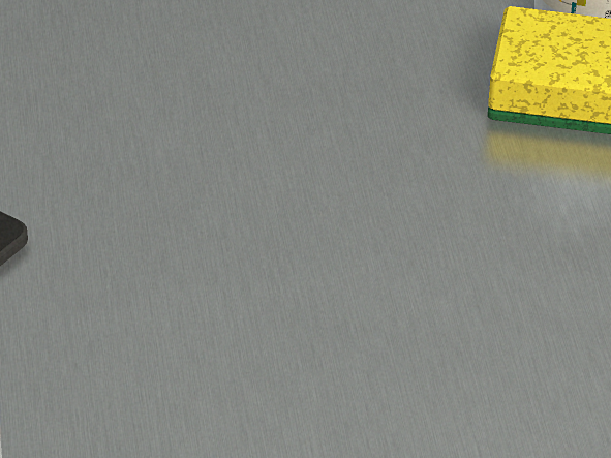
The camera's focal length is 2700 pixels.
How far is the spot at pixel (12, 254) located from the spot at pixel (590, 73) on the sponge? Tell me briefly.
It comes to 0.31 meters.
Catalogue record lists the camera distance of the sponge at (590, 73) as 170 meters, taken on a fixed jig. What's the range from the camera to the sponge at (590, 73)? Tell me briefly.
That 170 meters doesn't fit this picture. I'd estimate 1.4 meters.
